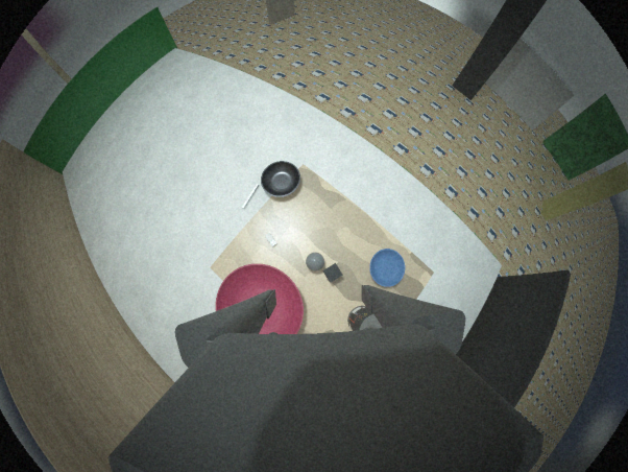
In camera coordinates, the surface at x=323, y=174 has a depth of 52.5 cm.
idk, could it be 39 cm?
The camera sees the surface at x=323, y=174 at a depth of 52.5 cm.
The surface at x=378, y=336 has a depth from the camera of 6.3 cm.
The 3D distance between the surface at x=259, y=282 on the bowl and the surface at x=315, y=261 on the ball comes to 13.4 cm.
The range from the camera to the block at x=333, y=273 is 45.1 cm.
